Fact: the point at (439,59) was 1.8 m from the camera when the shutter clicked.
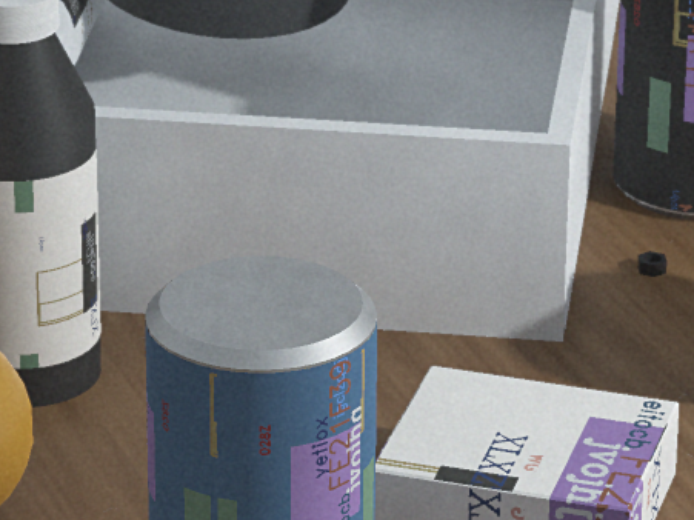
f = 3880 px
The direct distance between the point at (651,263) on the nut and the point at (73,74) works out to 0.3 m.
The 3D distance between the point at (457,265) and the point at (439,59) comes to 0.3 m.
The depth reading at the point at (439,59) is 1.8 m.
